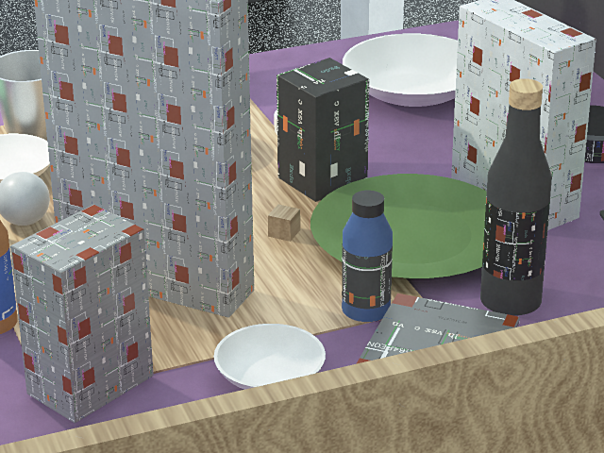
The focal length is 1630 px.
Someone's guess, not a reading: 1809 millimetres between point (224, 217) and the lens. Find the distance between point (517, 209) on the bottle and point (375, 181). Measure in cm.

28.4 centimeters

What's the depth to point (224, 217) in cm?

151.5 centimeters

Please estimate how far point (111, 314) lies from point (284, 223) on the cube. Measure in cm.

31.6 centimeters

